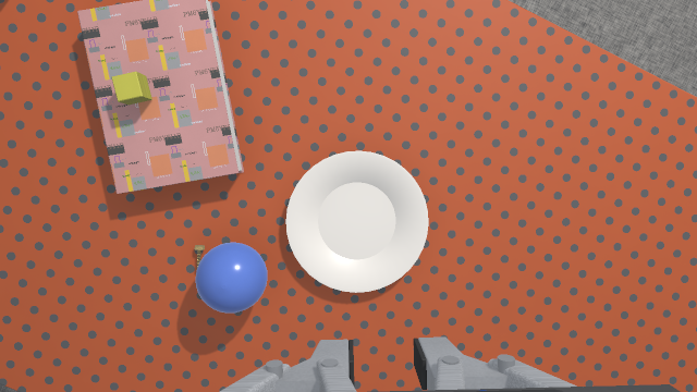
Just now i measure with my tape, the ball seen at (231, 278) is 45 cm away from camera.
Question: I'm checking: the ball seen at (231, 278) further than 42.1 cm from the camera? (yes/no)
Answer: yes

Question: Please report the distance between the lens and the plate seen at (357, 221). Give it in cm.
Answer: That's 52.2 cm.

